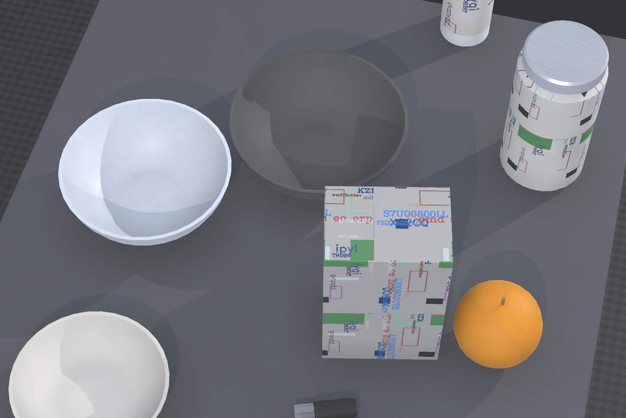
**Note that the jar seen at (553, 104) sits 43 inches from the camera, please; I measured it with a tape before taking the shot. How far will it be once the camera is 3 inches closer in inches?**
40

